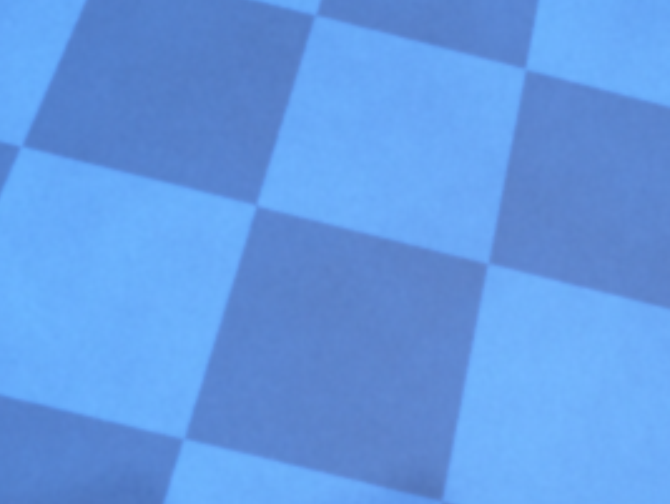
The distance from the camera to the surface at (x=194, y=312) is 19.5 cm.
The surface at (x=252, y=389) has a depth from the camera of 19 cm.
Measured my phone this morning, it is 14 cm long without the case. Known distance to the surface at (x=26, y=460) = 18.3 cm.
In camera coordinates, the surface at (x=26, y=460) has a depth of 18.3 cm.
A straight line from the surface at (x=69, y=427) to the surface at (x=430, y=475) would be 6.4 cm long.
